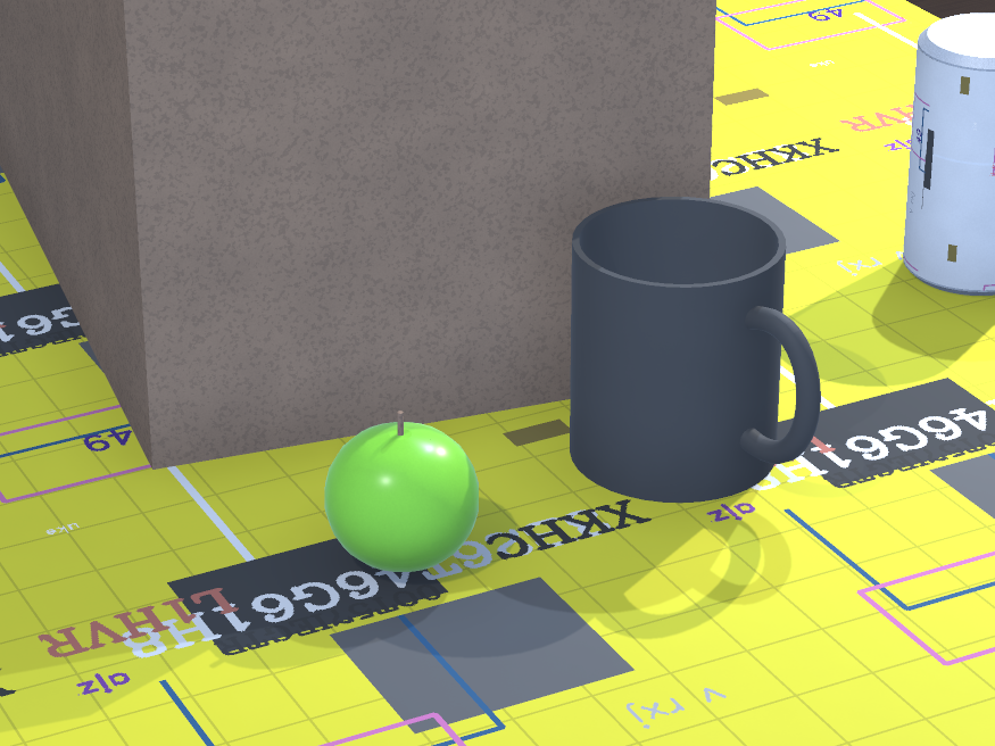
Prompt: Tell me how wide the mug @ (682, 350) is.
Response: 0.1 m.

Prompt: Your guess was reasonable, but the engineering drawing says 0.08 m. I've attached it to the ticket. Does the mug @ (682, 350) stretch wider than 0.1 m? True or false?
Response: False.

